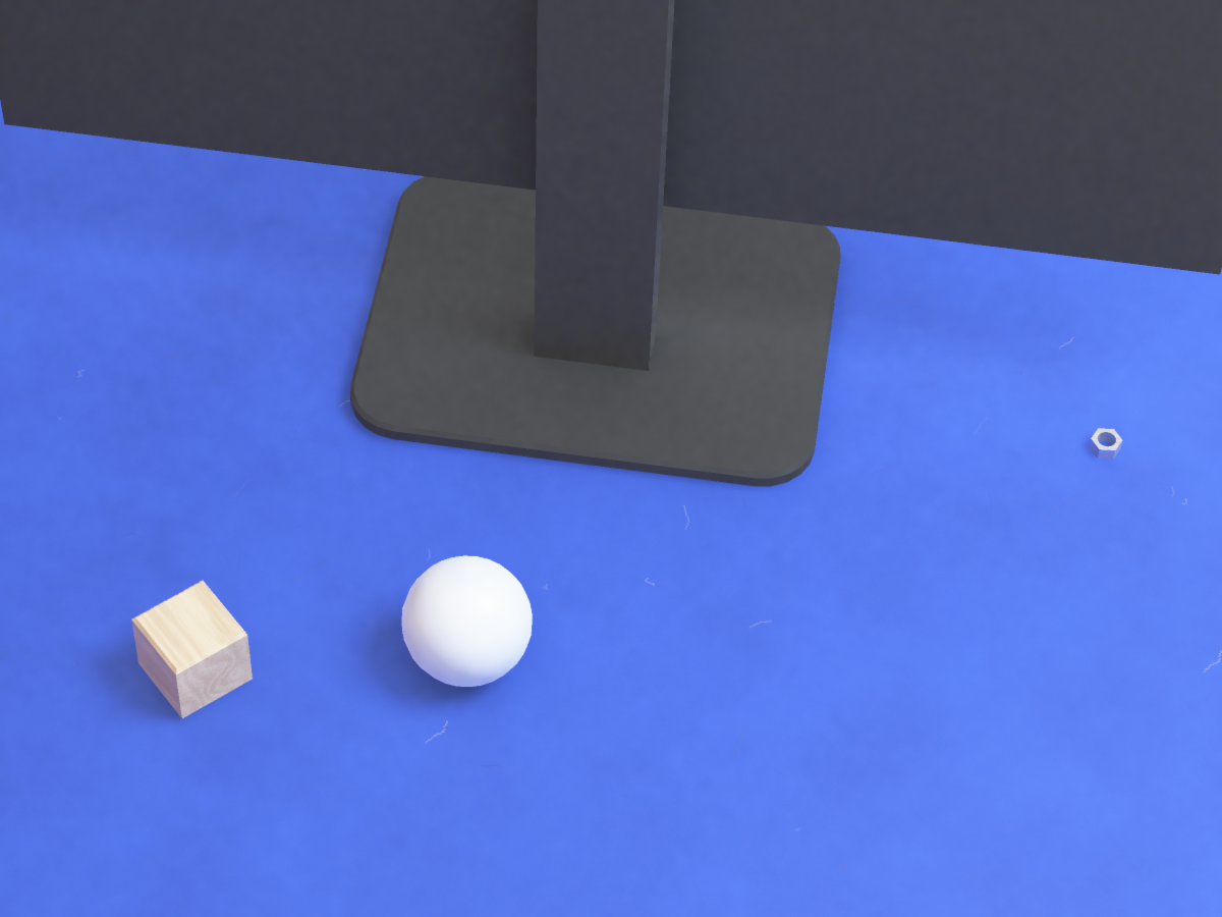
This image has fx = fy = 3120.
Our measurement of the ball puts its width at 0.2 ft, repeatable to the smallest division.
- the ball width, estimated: 0.2 ft
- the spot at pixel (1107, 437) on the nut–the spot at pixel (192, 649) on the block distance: 1.6 ft
